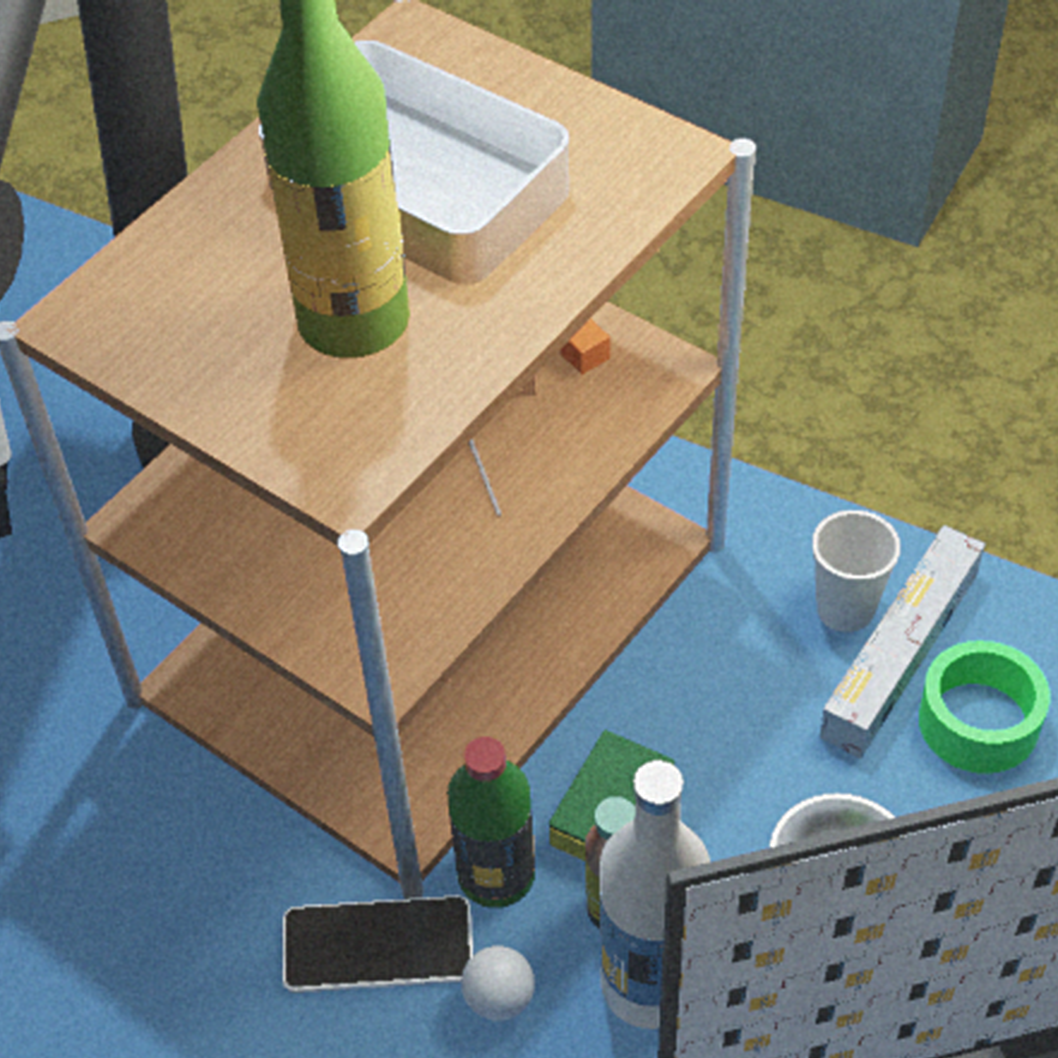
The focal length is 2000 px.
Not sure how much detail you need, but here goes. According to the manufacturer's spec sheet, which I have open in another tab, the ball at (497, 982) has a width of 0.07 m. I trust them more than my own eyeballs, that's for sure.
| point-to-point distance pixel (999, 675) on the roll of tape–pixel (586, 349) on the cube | 0.58 m |
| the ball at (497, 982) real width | 0.07 m |
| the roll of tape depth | 2.15 m |
